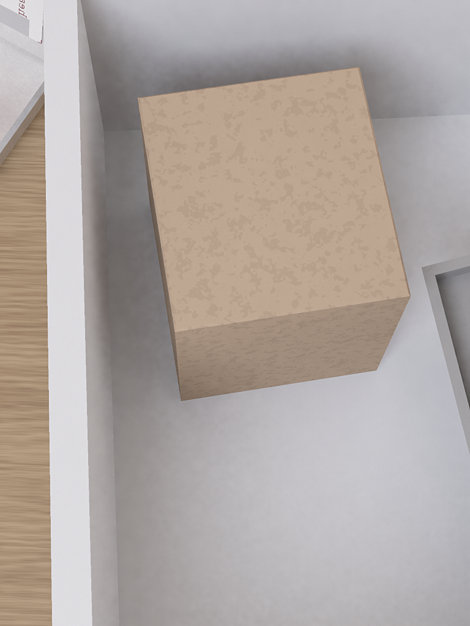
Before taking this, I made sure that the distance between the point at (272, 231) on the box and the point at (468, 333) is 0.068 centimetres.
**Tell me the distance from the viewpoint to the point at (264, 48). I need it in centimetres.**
48 centimetres.

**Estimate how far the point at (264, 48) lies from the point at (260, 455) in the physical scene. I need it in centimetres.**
15.9 centimetres.

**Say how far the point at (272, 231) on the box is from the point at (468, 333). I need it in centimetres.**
I think there's been a mix-up: it looks like 9.1 centimetres, not 0.068 centimetres.

